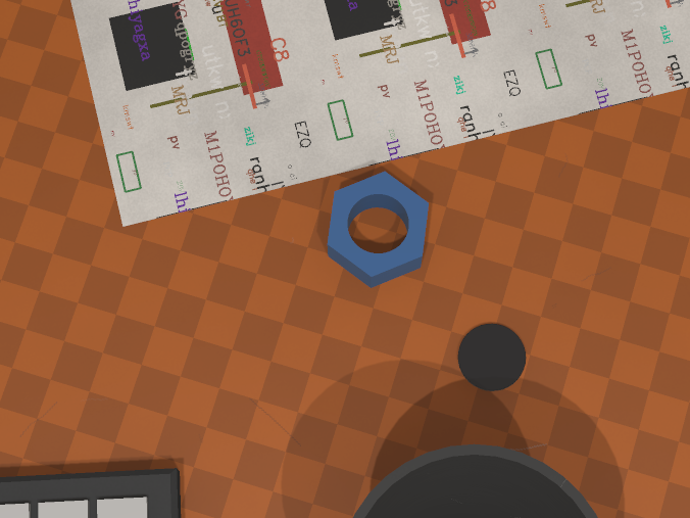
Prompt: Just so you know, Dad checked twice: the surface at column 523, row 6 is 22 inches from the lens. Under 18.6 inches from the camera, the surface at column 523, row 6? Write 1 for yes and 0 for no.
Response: 0

